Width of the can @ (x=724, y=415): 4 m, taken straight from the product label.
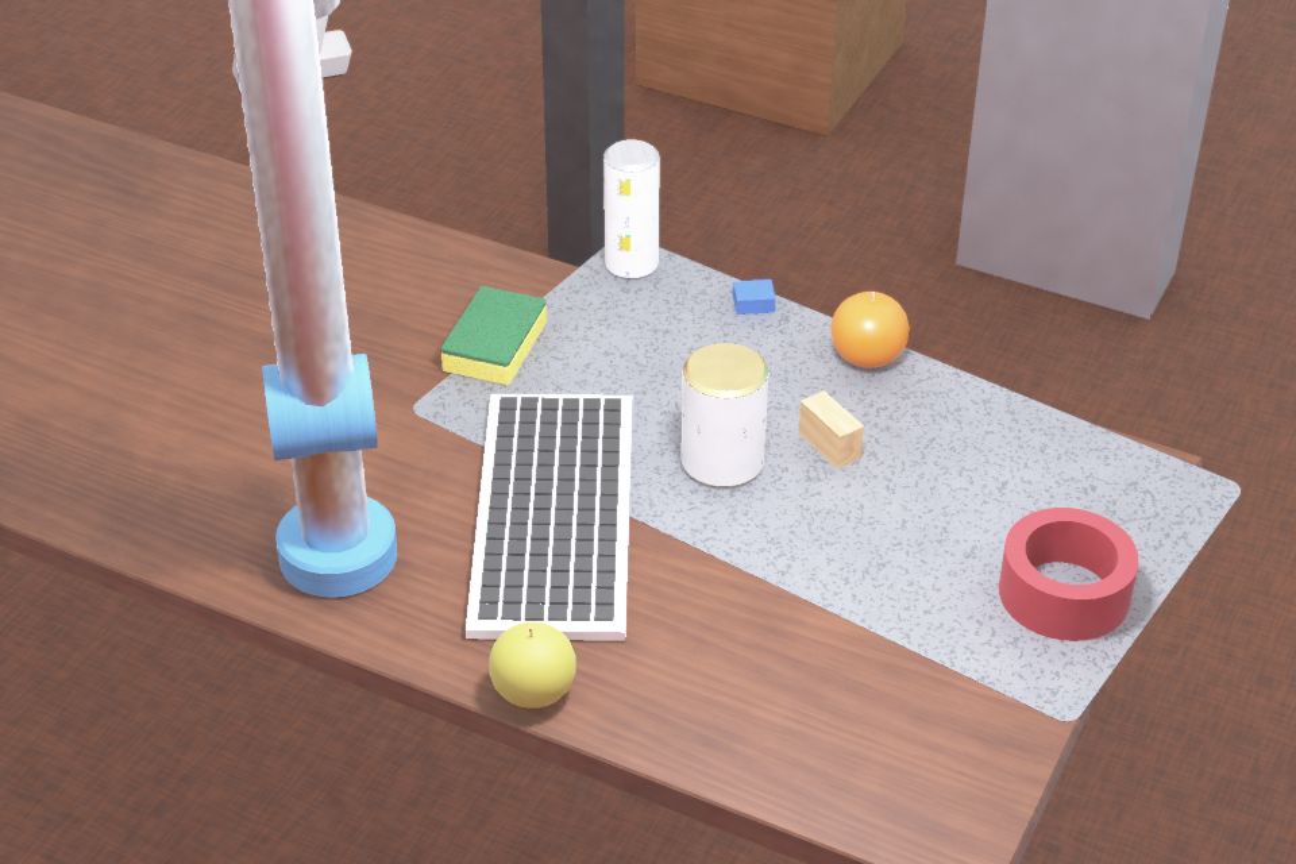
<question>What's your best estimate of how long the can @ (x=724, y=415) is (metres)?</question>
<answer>around 0.13 m</answer>
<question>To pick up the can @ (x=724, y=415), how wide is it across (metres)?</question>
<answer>About 0.07 m, going by the photo. Is 4 m a typo?</answer>
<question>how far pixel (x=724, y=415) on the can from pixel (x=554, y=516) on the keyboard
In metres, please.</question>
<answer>around 0.17 m</answer>
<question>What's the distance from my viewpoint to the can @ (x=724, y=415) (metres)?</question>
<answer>around 1.87 m</answer>
